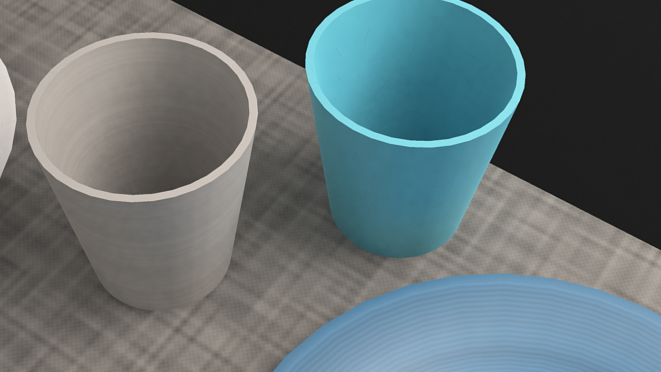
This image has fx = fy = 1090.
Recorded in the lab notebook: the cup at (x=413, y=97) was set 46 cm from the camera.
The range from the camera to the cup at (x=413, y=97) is 46 cm.
